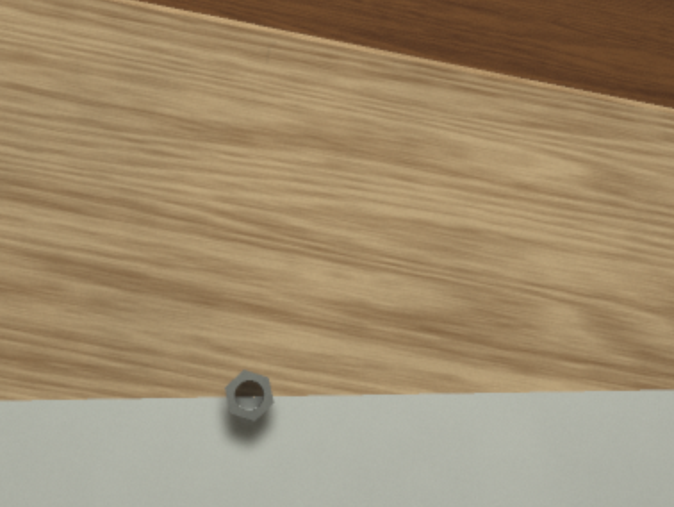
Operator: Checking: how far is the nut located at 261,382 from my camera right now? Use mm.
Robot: 205 mm.
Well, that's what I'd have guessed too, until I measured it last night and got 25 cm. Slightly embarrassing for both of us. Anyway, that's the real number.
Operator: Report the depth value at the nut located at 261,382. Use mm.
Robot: 250 mm.
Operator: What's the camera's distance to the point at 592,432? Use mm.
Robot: 265 mm.
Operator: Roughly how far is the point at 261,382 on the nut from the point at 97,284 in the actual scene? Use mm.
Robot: 52 mm.
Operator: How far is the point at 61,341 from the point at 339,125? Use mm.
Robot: 97 mm.
